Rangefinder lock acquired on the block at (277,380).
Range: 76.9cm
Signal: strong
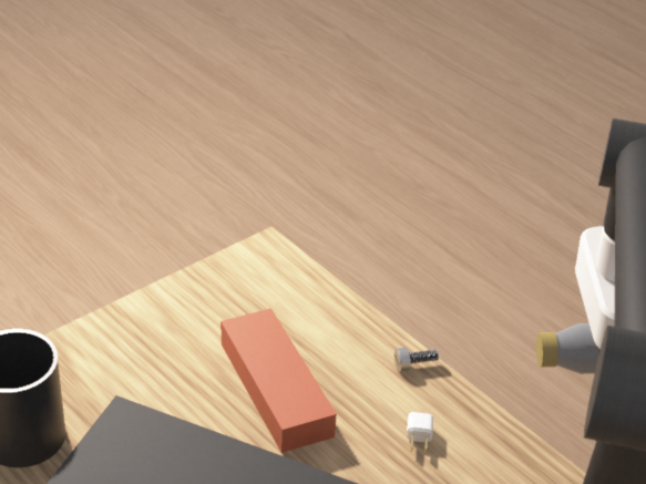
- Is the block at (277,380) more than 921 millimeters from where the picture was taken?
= No.
